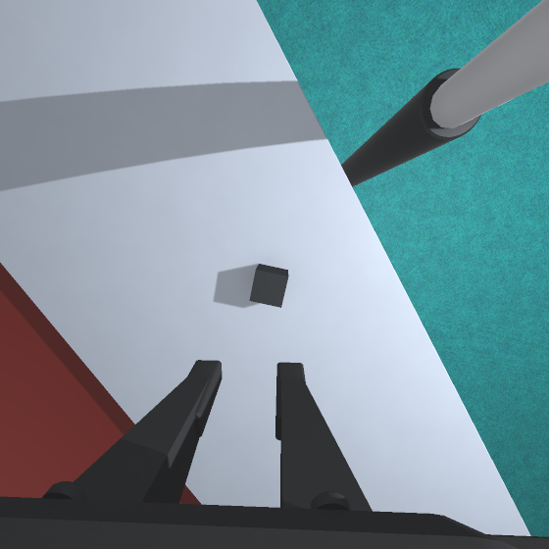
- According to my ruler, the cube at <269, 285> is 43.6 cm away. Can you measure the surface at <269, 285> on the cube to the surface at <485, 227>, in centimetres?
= 146.3
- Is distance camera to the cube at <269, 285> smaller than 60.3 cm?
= Yes.
